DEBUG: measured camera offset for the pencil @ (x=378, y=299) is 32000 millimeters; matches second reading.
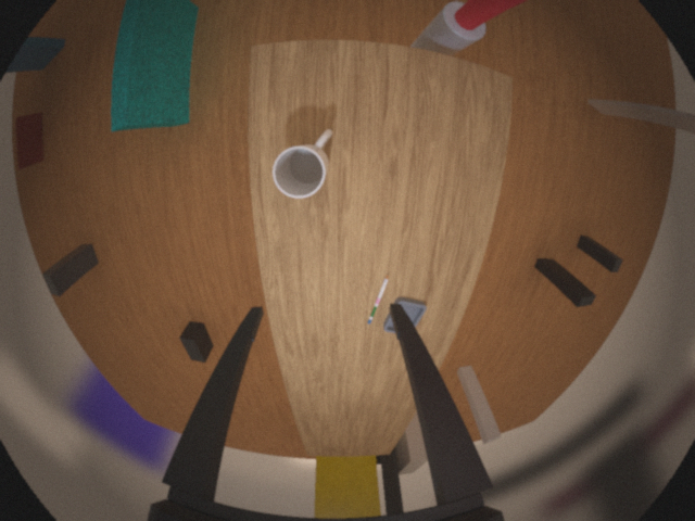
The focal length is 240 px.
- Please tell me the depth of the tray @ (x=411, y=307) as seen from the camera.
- 558 millimeters
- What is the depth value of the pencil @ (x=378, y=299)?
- About 537 millimeters, going by the photo. Is 32000 millimeters a typo?
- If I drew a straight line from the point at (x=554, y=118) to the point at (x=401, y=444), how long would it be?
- 3255 millimeters
